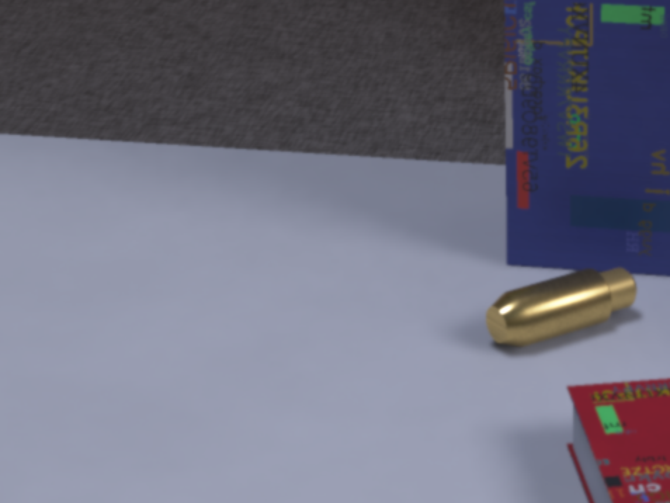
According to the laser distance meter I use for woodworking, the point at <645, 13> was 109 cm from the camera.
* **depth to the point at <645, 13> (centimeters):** 109
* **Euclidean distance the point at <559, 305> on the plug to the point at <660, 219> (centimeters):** 7
